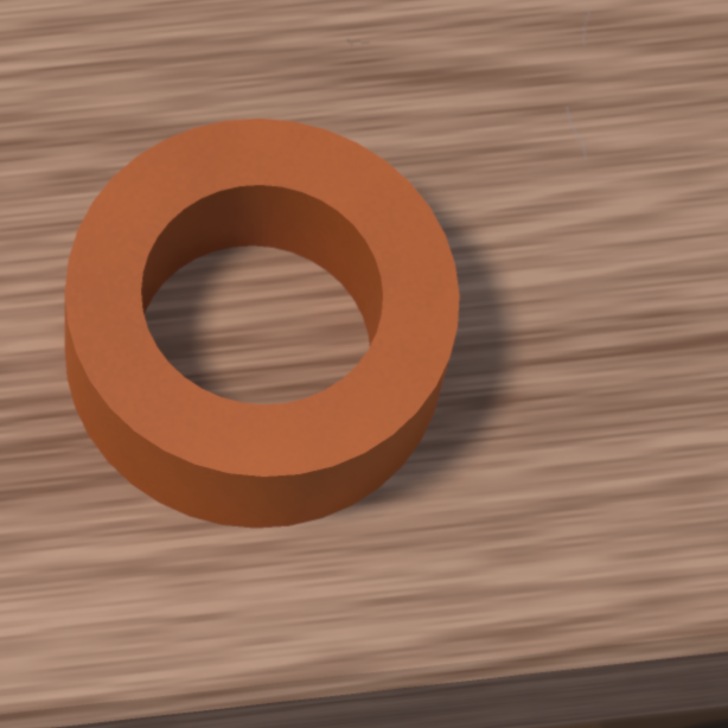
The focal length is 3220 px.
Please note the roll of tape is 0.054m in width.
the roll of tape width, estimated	0.054m
